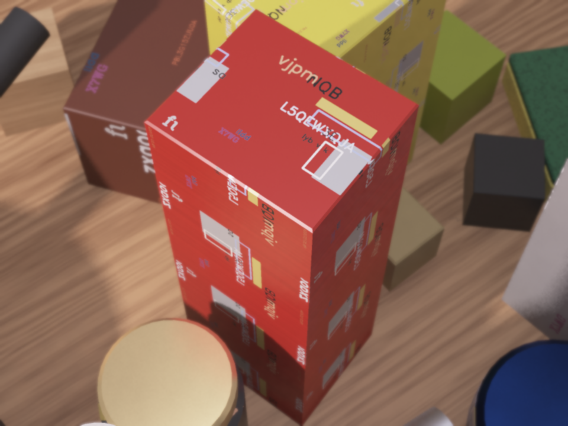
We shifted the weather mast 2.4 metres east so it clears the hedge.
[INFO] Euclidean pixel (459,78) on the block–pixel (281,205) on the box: 0.26 metres
